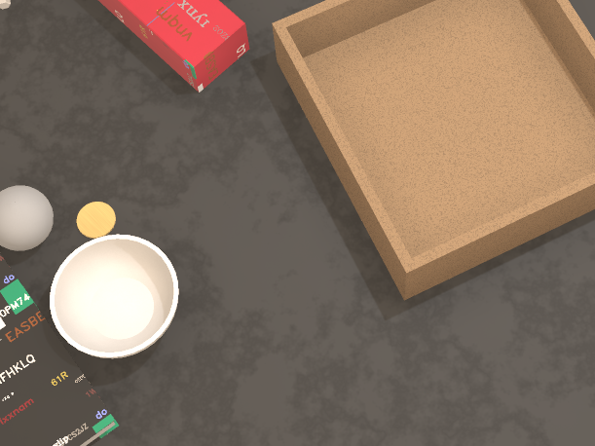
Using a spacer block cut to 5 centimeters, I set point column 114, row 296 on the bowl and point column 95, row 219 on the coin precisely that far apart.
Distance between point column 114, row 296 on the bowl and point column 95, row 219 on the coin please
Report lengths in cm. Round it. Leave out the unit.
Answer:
5
